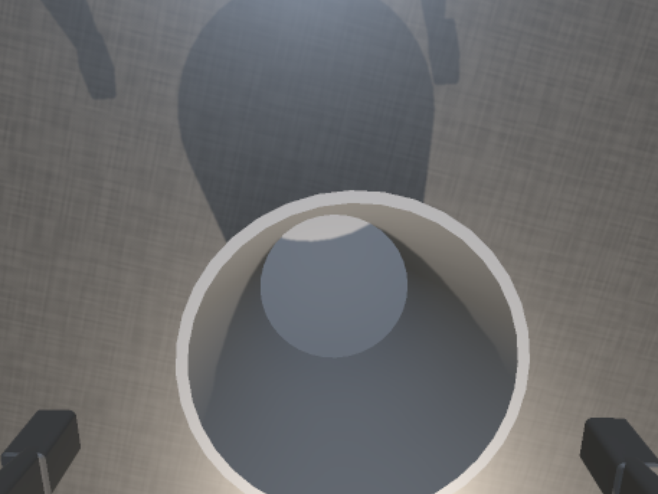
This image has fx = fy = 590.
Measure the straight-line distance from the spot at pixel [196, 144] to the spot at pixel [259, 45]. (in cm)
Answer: 4.2 centimeters.
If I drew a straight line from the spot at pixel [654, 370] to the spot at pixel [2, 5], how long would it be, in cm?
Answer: 28.3 centimeters.
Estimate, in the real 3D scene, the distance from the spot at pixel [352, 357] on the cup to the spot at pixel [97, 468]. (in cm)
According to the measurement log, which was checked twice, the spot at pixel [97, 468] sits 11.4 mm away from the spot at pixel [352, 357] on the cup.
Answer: It looks closer to 11.4 centimeters, so I'd double-check that 11.4 mm.
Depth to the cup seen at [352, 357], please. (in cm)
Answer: 22.8 centimeters.
